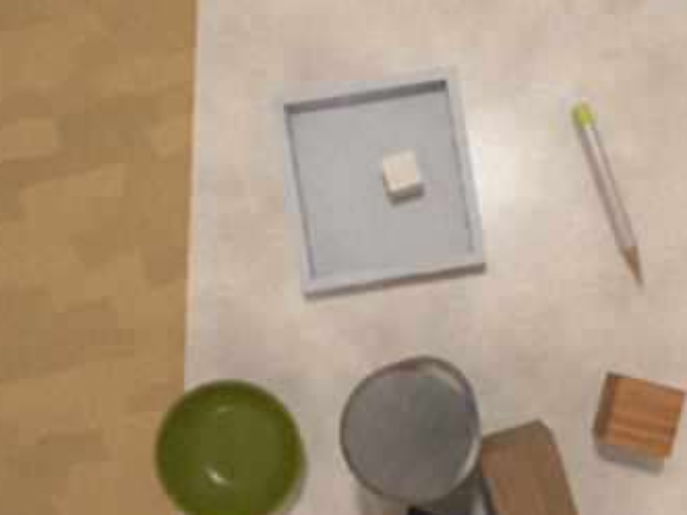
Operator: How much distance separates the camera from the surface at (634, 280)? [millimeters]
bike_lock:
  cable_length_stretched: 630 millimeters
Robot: 417 millimeters.
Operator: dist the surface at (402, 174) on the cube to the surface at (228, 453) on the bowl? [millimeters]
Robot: 204 millimeters.
